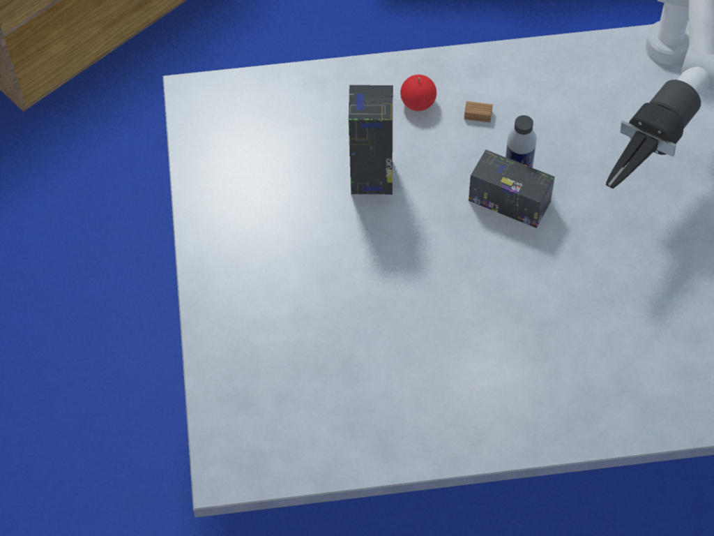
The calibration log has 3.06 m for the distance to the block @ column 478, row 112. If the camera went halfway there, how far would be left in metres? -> 1.53
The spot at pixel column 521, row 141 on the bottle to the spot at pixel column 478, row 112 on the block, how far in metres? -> 0.19
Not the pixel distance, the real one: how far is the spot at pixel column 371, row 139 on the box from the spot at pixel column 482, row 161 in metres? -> 0.23
